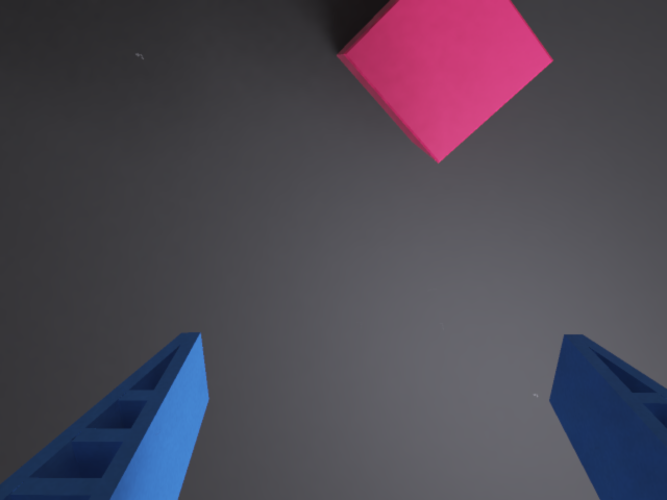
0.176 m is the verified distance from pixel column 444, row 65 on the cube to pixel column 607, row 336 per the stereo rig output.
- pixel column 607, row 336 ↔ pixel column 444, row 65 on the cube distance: 0.176 m
